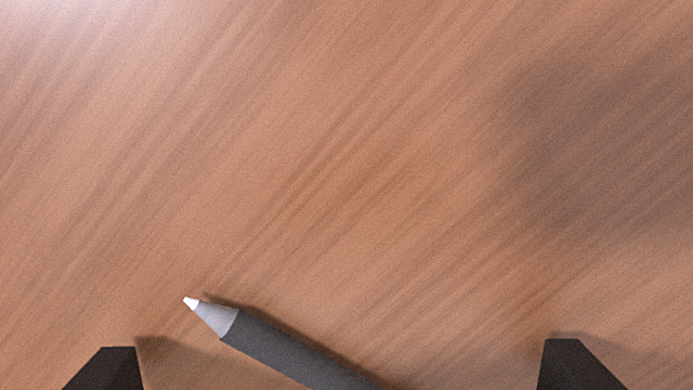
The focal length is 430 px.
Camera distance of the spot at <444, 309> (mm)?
102
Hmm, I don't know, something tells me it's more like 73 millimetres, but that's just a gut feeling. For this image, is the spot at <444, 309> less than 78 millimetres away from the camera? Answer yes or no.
no
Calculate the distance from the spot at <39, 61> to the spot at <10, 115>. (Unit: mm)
13
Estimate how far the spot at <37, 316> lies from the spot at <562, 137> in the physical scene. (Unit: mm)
124
